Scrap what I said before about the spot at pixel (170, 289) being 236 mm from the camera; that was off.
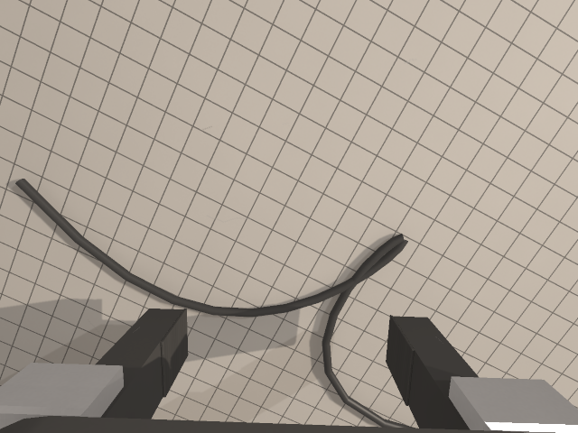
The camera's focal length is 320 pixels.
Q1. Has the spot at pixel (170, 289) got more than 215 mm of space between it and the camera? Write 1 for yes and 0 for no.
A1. 0

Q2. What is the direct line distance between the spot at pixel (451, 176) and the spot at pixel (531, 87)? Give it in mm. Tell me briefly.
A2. 46 mm or so.

